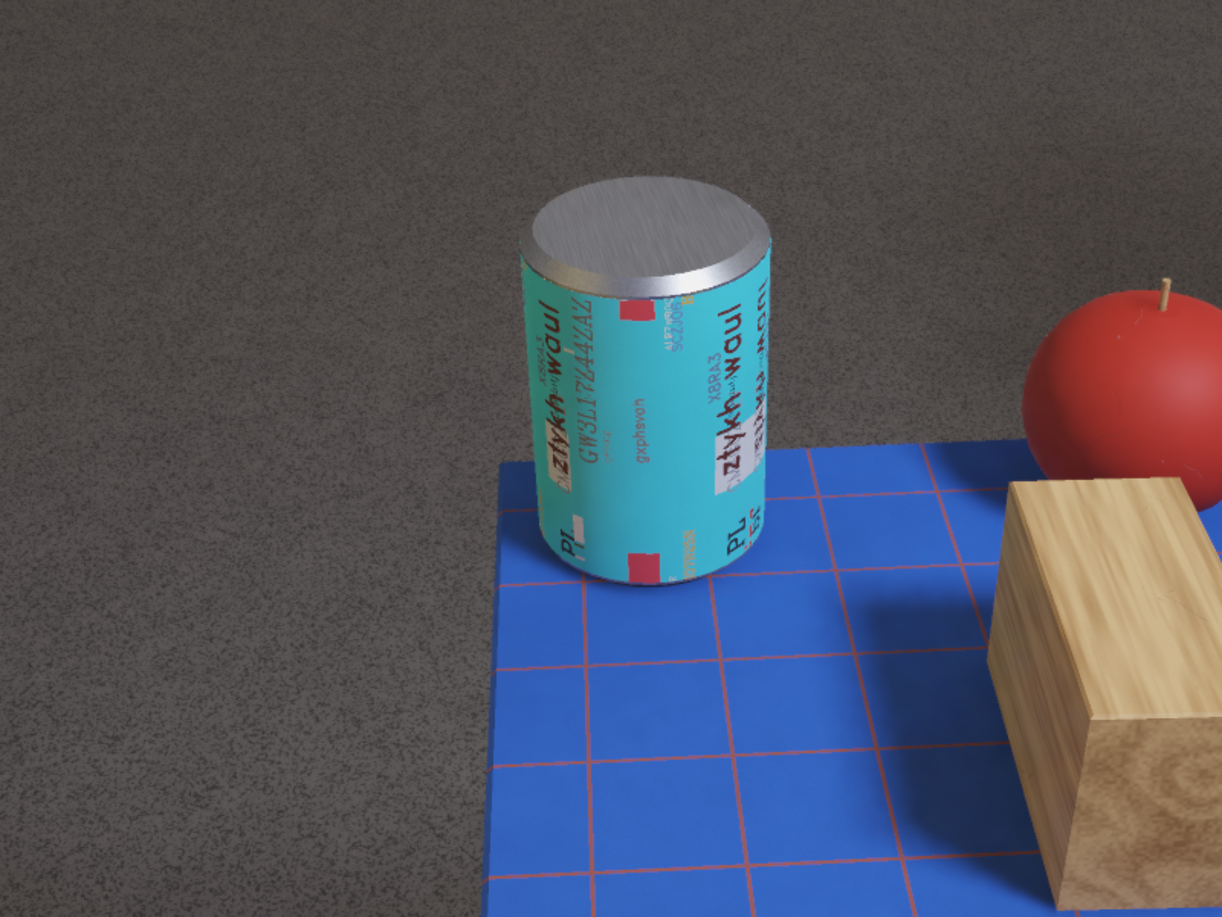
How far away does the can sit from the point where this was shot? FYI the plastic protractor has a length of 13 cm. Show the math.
Actual size ≈ 12.6 cm
Endpoints: (644, 176), (644, 586)
Size in pixels = 586 − 176 = 410 px
Focal length ≈ 1670 px
Distance = focal length × actual size ÷ size in pixels = 1670 × 12.6 ÷ 410 = 51.3 cm
